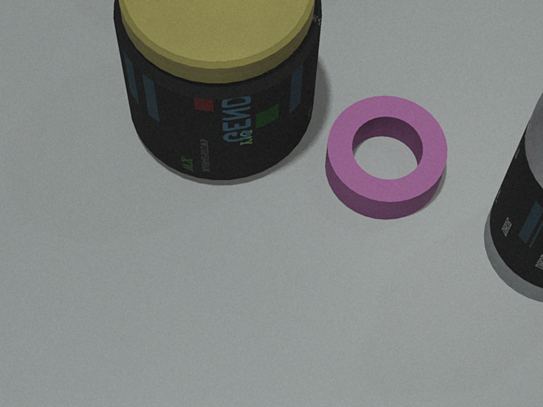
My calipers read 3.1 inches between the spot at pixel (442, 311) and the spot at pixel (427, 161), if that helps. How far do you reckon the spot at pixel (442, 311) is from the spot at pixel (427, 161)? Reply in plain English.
You said it's 3.1 inches.
